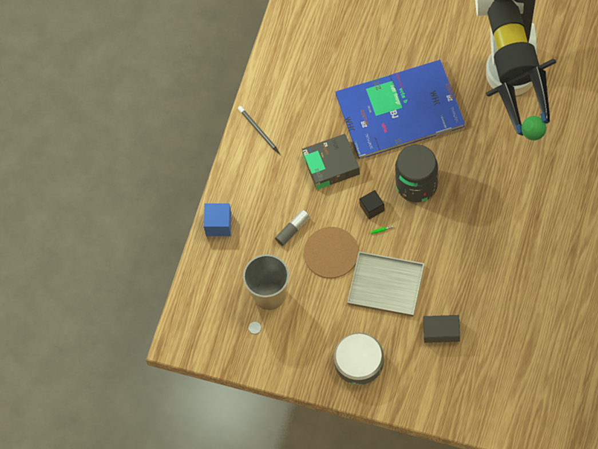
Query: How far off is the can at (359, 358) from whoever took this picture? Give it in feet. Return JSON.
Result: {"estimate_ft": 12.3}
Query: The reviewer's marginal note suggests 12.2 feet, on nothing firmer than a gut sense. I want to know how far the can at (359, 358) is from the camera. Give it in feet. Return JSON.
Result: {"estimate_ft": 12.3}
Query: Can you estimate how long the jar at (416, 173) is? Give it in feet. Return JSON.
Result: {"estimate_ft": 0.3}
